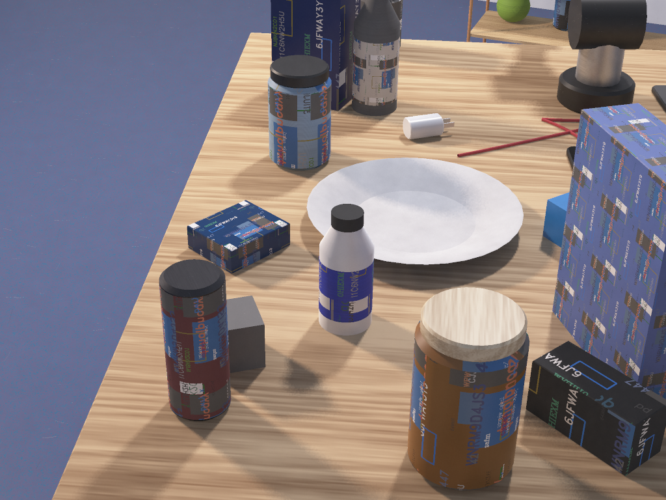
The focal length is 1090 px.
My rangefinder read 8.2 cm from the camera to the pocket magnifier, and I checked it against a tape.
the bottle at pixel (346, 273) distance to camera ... 99 cm
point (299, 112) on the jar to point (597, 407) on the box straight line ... 55 cm
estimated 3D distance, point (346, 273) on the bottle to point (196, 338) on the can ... 18 cm
